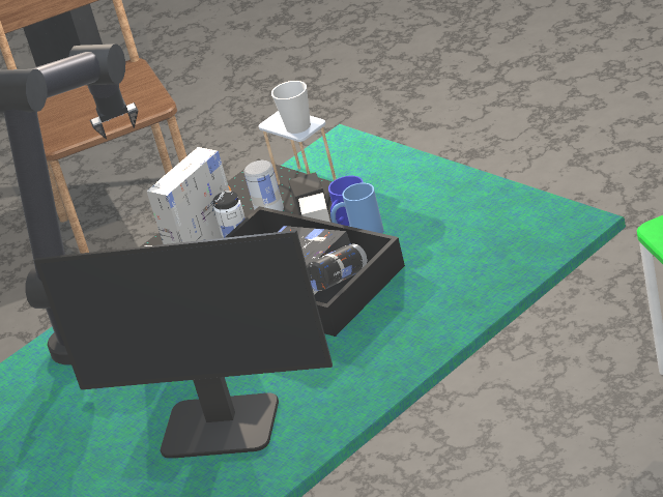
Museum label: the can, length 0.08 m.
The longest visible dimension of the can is 0.08 m.
